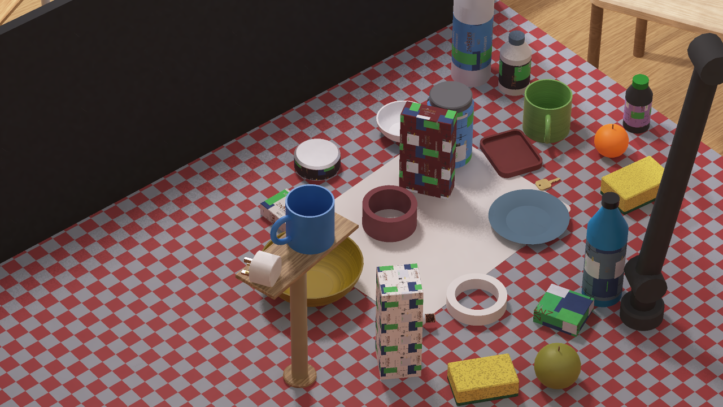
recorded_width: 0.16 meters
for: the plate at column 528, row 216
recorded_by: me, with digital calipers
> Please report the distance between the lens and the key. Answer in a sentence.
It's 5.11 meters away.
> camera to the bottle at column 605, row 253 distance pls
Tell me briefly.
4.76 meters from the camera.
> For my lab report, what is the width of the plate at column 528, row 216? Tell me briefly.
0.16 meters
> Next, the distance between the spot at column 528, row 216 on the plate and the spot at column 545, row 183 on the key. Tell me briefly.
Straight line: 0.11 meters.
